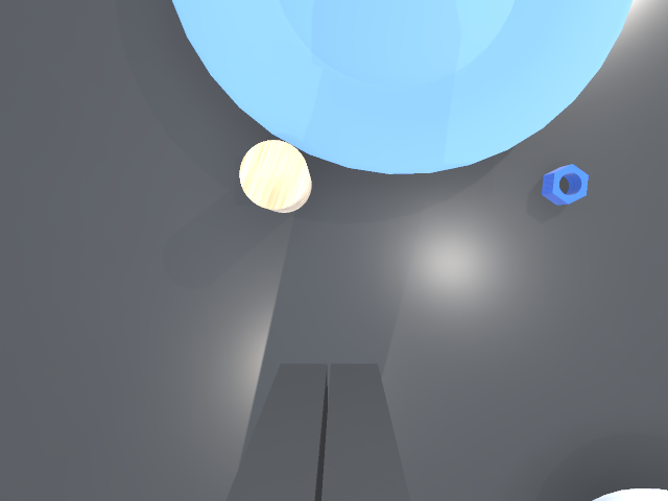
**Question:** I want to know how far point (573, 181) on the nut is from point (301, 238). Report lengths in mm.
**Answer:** About 160 millimetres.

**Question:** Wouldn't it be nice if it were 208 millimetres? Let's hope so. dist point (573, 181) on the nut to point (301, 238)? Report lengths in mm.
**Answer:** About 160 millimetres.

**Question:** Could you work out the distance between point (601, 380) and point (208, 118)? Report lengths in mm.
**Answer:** About 280 millimetres.

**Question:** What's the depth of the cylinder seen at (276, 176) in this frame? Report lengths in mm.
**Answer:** About 165 millimetres.

